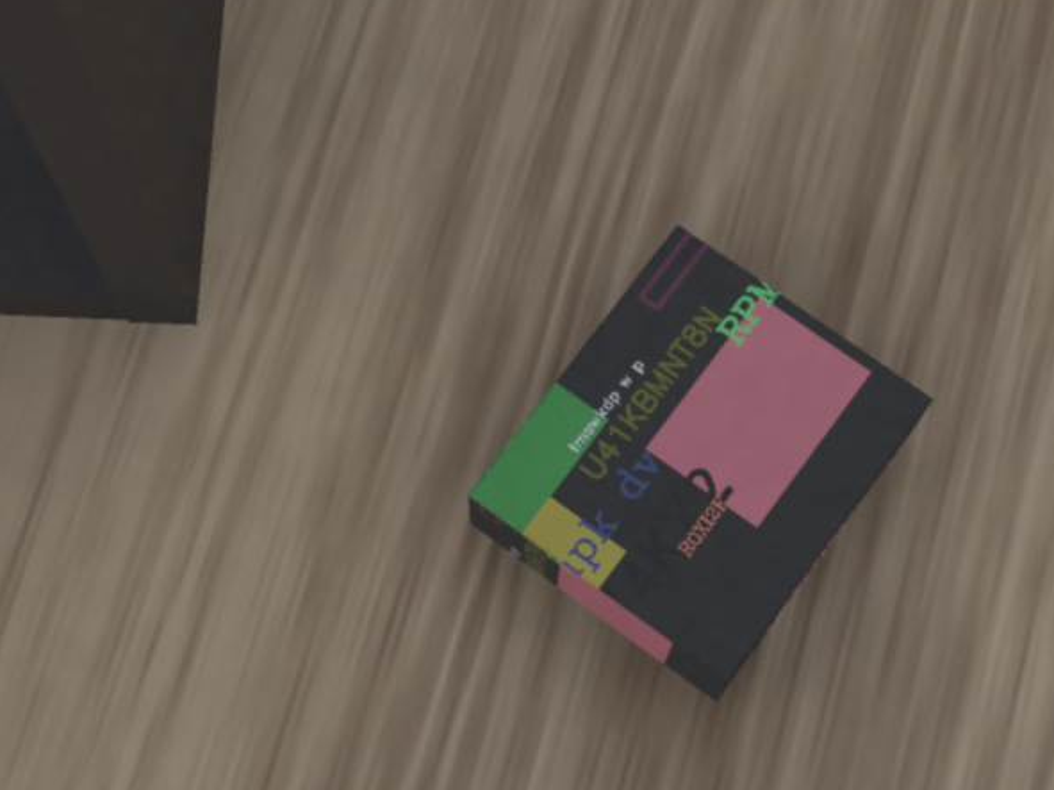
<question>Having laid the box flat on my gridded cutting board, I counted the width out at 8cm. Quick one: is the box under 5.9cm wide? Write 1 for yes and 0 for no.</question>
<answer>0</answer>
